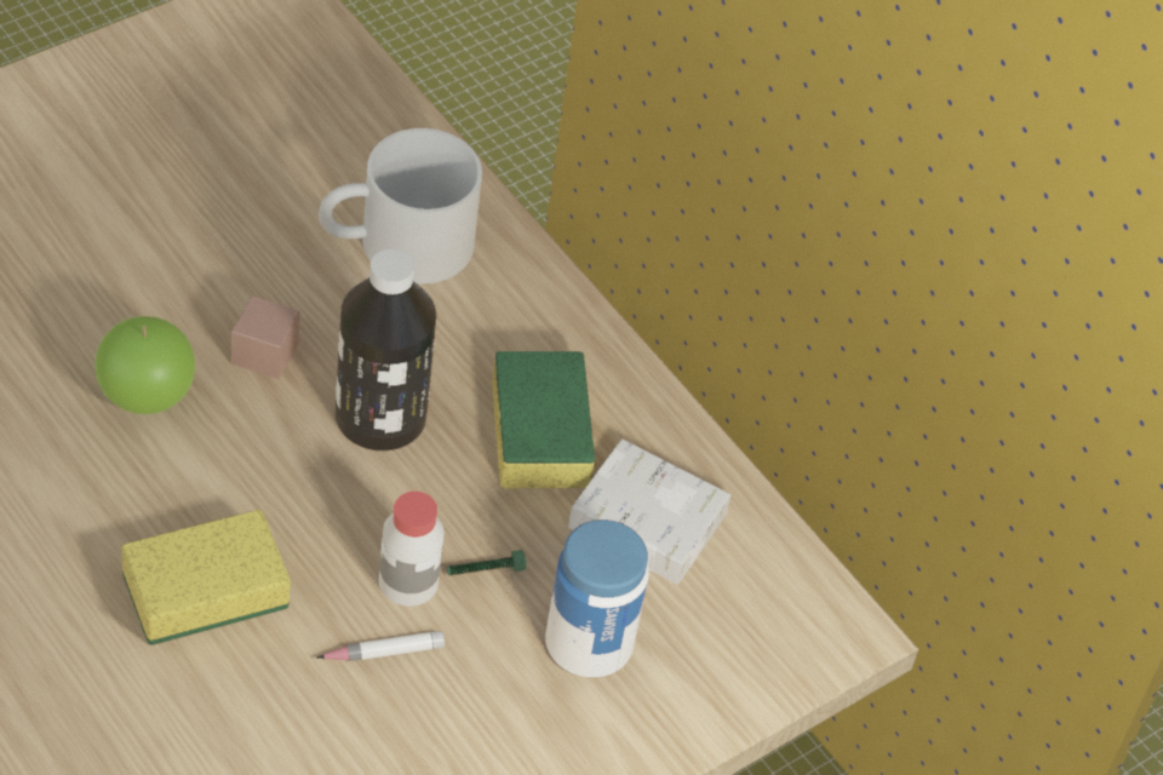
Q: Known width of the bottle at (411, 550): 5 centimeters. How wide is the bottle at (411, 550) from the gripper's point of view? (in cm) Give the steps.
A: Actual span = 5.0 cm, as given
So the width is 5.0 cm.
